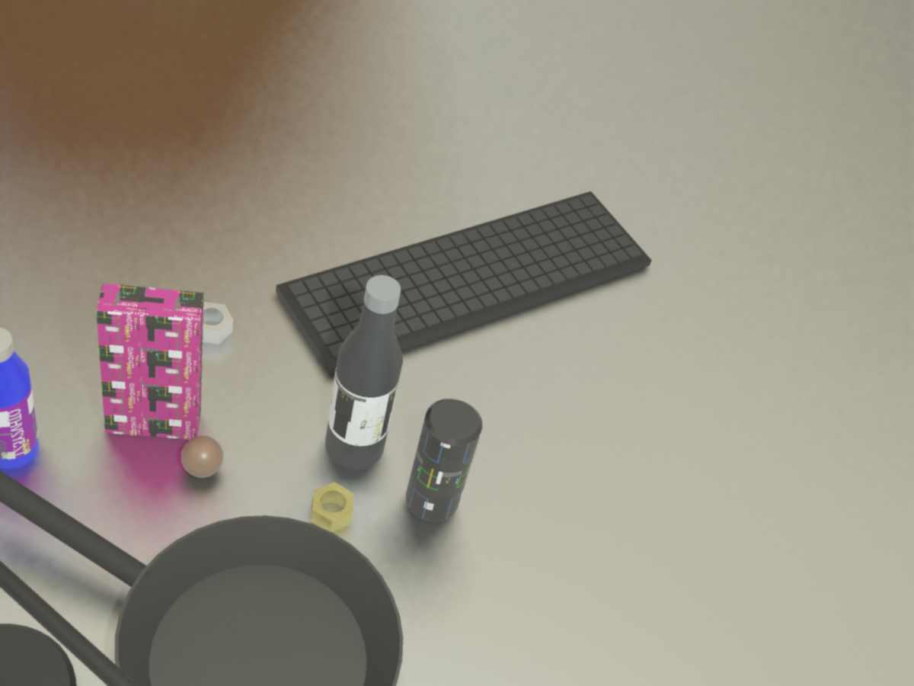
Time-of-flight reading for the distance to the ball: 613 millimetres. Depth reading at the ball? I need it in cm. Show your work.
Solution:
Distance from the camera ≈ 61.3 cm (as stated)
So the depth is 61.3 cm.
